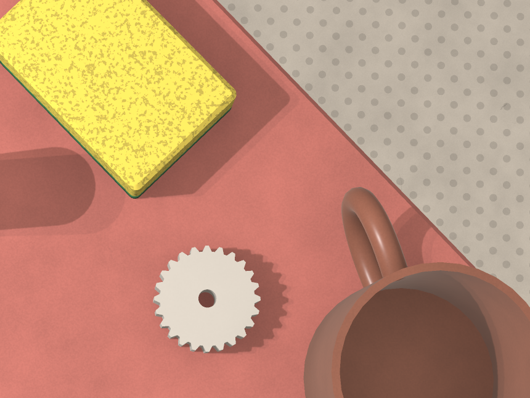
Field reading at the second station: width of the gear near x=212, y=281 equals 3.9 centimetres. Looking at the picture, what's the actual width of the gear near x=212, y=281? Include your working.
Real span ≈ 3.9 cm (your figure)
So the width is 3.9 cm.
